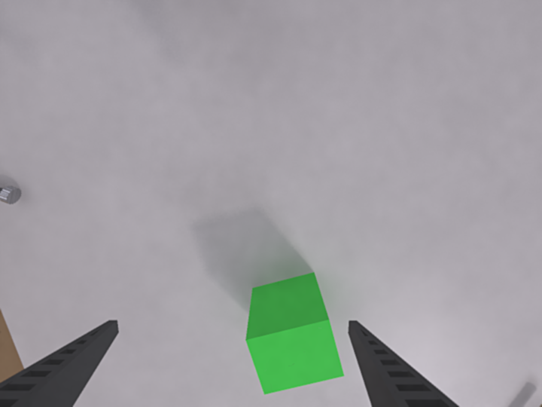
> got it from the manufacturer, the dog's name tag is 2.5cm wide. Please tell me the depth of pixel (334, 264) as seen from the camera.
It's 26.3cm away.
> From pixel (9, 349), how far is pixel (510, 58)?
approx 80.2cm
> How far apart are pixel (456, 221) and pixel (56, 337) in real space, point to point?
Roughly 38.3cm in a straight line.
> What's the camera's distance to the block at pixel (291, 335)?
Its depth is about 19.8cm.
